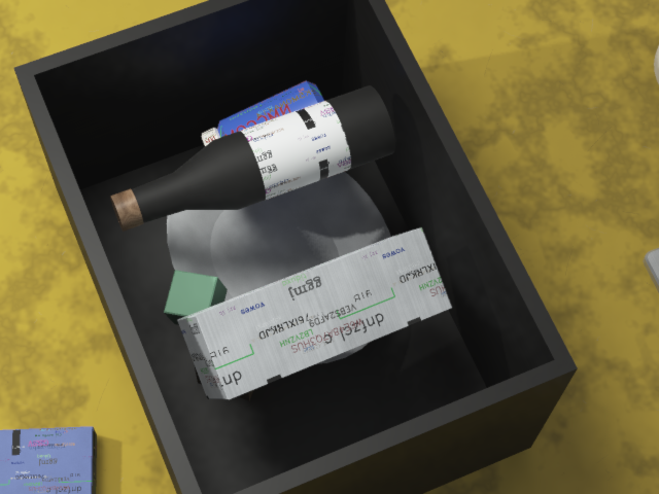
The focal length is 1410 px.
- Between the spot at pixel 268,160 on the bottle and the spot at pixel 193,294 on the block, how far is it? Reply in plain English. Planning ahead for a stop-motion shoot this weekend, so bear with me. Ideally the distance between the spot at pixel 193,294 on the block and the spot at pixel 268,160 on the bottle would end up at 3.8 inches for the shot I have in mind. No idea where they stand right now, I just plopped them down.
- Measured in 3D, the distance from the spot at pixel 193,294 on the block to the spot at pixel 268,160 on the bottle is 4.9 inches.
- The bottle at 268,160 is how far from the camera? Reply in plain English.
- The distance between the lens and the bottle at 268,160 is 44.2 inches.
